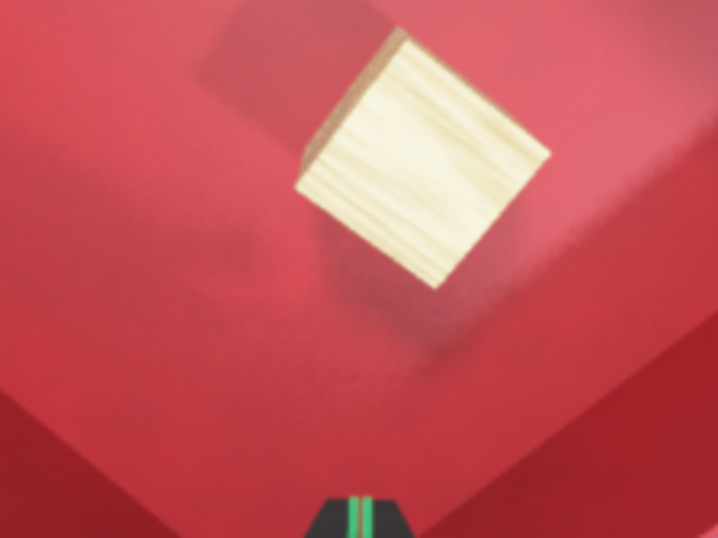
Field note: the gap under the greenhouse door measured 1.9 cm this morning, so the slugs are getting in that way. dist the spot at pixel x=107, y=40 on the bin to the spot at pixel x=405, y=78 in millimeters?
76mm
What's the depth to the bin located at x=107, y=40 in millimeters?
190mm
